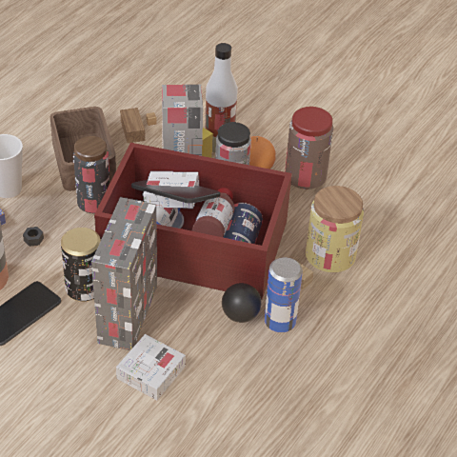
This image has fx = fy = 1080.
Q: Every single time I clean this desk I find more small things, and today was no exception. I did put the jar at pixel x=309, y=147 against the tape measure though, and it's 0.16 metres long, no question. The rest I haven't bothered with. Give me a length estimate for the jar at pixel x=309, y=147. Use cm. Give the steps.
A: True size = 16.0 cm (as stated)
There's nothing to calculate: the length is 16.0 cm.
